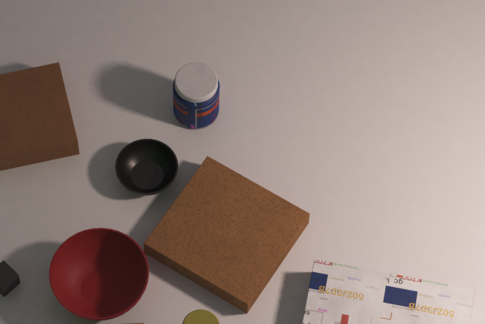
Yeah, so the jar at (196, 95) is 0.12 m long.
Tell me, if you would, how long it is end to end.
0.12 m.
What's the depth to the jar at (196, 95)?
2.7 m.
